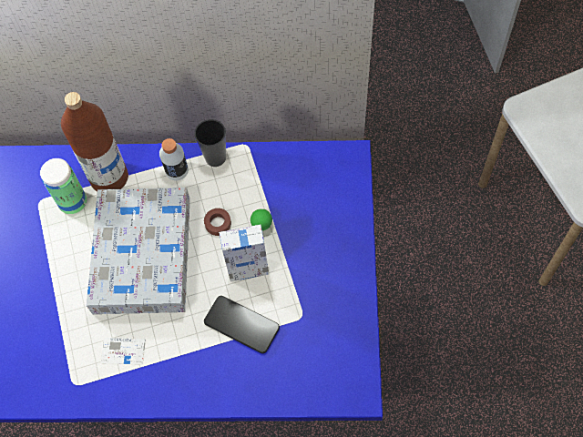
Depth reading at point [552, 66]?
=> 3.02 meters.
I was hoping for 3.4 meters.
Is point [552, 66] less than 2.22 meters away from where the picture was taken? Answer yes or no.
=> No.
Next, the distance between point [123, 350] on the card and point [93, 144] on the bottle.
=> 0.42 meters.
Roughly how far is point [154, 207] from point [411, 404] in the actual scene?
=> 1.1 meters.
